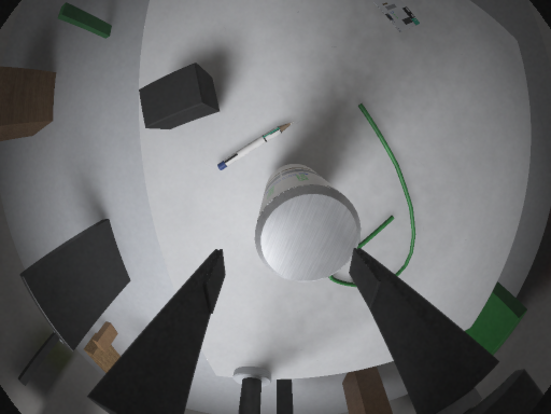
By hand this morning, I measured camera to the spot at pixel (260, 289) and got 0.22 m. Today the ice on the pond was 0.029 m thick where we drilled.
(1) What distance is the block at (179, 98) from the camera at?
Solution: ~0.12 m
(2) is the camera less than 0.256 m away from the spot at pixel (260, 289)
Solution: Yes
